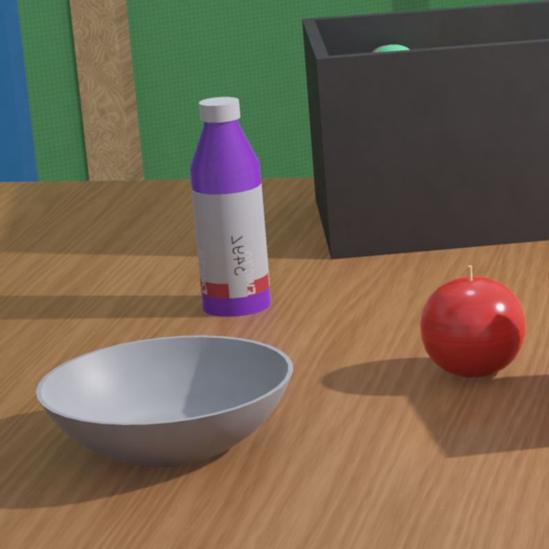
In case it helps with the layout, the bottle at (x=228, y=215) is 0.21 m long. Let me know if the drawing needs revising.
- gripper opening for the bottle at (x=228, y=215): 0.06 m
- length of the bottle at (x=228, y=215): 0.21 m
